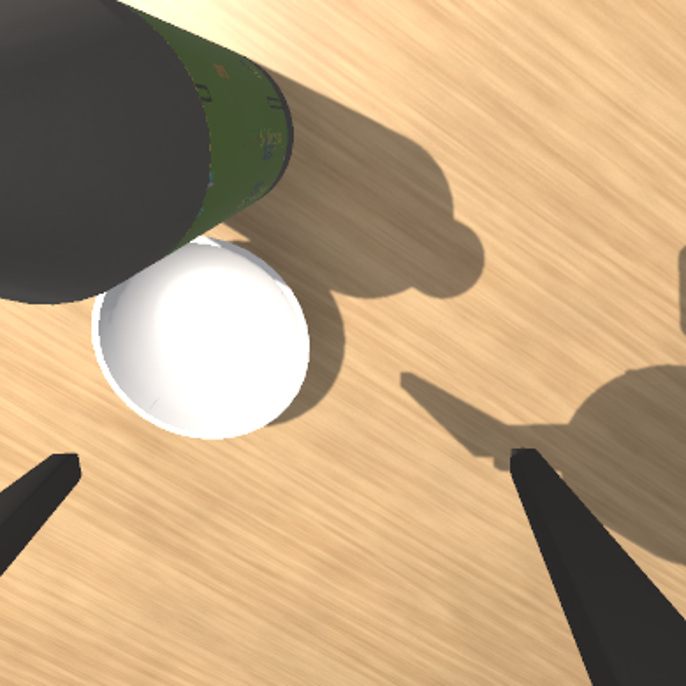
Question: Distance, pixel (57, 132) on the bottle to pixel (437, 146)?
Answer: 16.8 cm.

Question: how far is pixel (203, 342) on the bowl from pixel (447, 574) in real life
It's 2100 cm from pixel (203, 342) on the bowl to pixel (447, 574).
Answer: I think there's been a mix-up: it looks like 18.2 cm, not 2100 cm.

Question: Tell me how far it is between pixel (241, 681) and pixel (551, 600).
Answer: 18.9 cm.

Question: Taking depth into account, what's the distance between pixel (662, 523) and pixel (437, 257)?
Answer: 18.6 cm.

